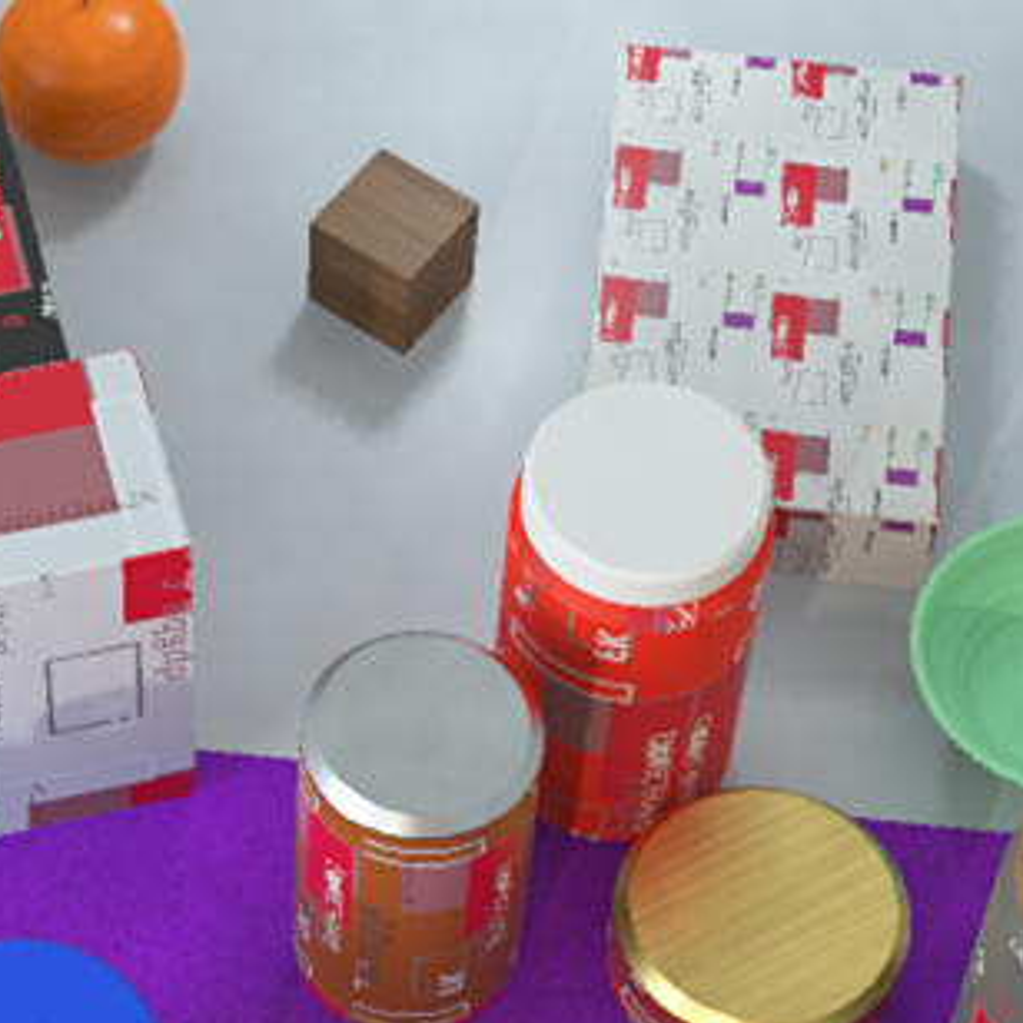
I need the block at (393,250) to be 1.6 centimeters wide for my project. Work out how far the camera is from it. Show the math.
Actual span ≈ 5.4 cm
Edge pixels: (323, 209), (460, 291)
Span in the image = √((460 − 323)² + (291 − 209)²) = 160 px
Focal length ≈ 4160 px
Depth = focal length × actual span / span in the image = 4160 × 5.4 / 160 = 140.4 cm
